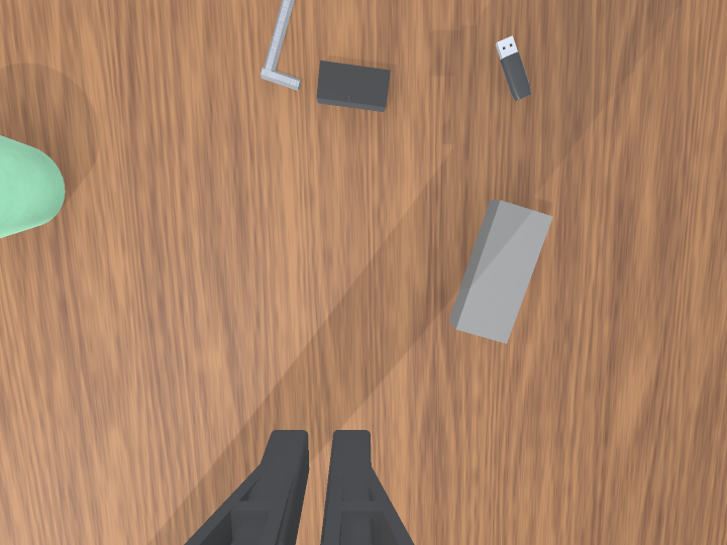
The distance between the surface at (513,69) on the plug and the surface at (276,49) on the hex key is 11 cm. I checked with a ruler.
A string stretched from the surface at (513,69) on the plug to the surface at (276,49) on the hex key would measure 11 cm.
